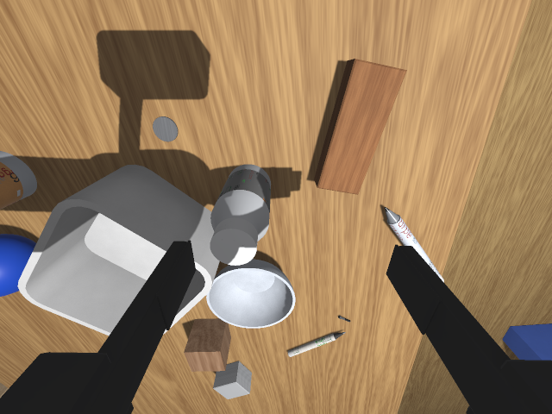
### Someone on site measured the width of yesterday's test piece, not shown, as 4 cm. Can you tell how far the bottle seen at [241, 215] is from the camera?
Approximately 15.5 cm.

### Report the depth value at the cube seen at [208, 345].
Approximately 30.7 cm.

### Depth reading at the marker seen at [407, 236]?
Approximately 25.1 cm.

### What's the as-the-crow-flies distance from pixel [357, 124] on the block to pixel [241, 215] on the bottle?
Approximately 11.9 cm.

